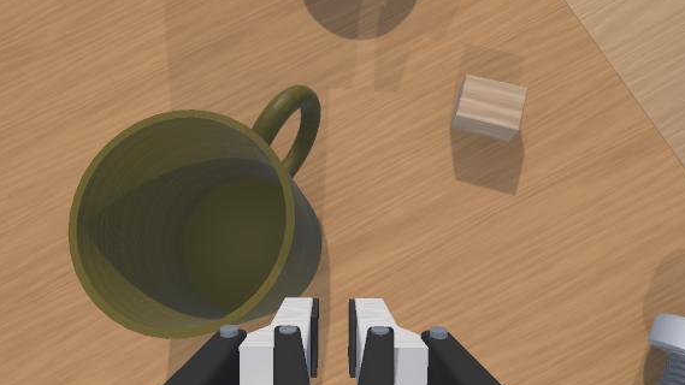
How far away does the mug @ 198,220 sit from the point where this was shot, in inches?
I'd say 10.7 inches.
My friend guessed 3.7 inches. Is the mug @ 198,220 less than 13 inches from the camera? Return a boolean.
true
